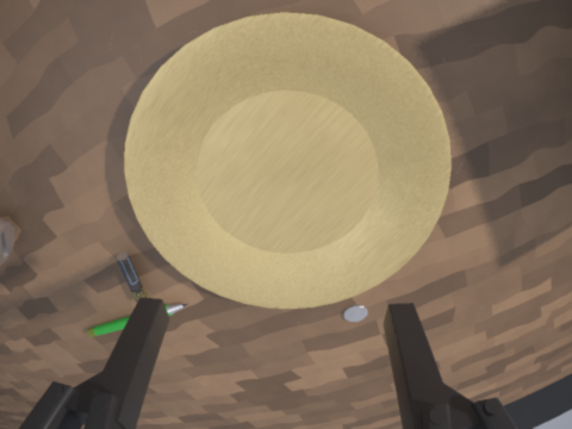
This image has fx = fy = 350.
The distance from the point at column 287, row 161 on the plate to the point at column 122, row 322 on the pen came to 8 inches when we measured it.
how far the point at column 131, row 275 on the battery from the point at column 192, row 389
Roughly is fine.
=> 7 inches
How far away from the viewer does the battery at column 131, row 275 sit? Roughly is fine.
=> 9 inches
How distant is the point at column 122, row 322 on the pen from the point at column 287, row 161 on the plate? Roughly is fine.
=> 8 inches
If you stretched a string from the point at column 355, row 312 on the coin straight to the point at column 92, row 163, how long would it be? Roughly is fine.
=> 9 inches
